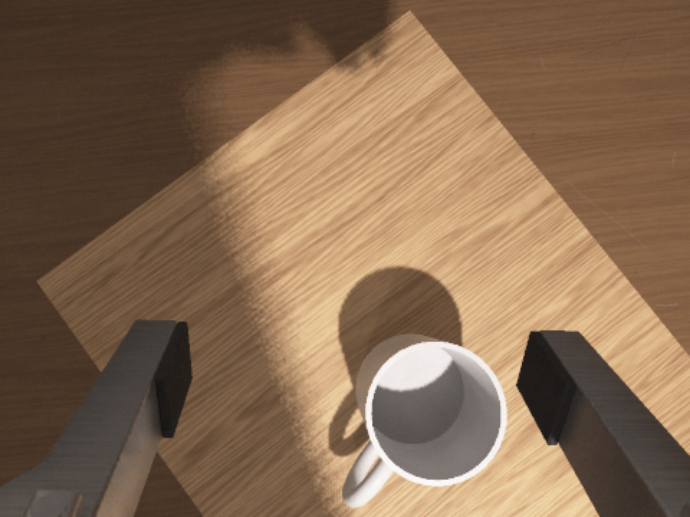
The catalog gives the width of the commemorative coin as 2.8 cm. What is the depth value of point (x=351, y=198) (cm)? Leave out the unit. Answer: 36.2
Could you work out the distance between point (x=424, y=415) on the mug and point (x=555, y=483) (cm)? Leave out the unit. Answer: 9.8
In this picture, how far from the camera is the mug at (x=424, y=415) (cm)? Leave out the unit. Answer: 34.7
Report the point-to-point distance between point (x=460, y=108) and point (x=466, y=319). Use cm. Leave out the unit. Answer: 14.9
